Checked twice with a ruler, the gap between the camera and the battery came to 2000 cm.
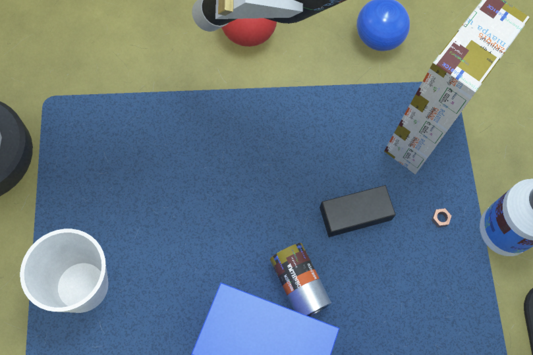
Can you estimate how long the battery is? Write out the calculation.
2000 cm can't be right, so I'll go by the picture.
Depth ~ 63.6 cm
Endpoints: (284, 249), (316, 313)
Size in pixels = sqrt((316 - 284)**2 + (313 - 249)**2) = 72 px
Focal length ~ 720 px
Physical size = depth * size in pixels / focal length = 63.6 * 72 / 720 = 6.4 cm
